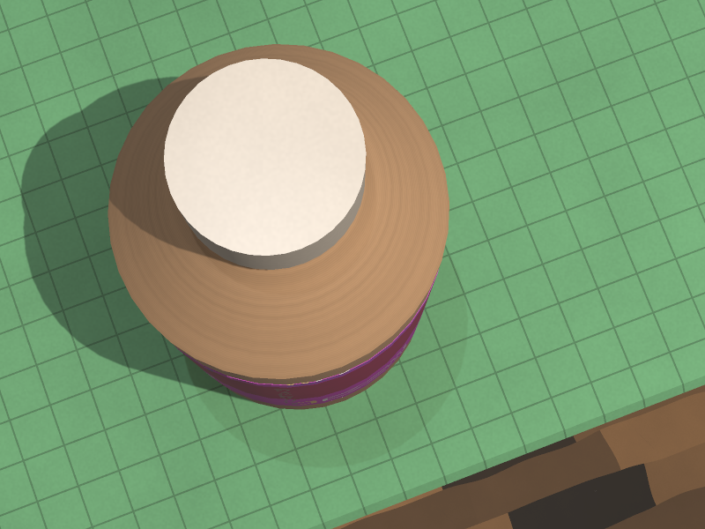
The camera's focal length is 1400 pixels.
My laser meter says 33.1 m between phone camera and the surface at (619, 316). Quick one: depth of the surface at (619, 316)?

I think there's been a mix-up: it looks like 33.1 cm, not 33.1 m.

